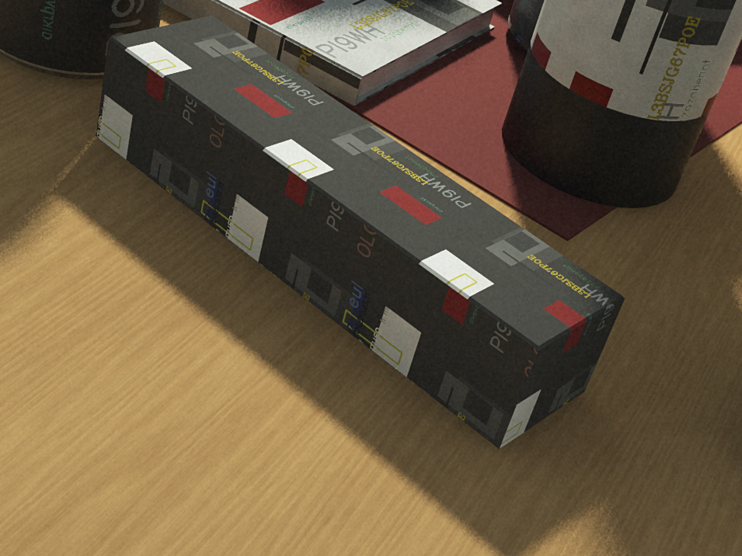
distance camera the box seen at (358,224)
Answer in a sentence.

The camera sees the box seen at (358,224) at a depth of 0.396 m.

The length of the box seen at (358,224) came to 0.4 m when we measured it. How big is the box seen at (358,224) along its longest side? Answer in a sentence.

The overall length of the box seen at (358,224) works out to 0.4 m.

